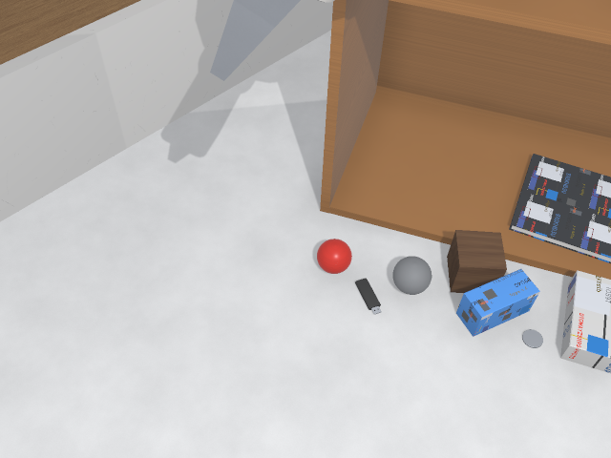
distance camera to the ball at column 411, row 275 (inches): 24.9
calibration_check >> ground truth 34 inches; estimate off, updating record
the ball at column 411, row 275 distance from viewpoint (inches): 34
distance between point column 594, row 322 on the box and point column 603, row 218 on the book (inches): 7.8
